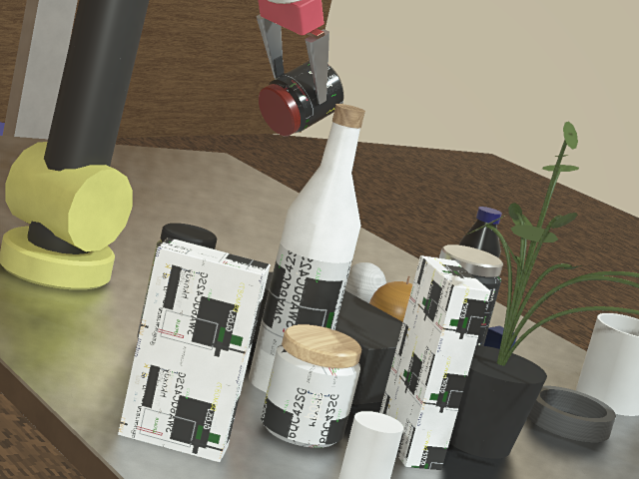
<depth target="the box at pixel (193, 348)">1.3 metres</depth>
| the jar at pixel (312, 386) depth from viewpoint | 1.38 metres |
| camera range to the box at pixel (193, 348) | 1.3 metres |
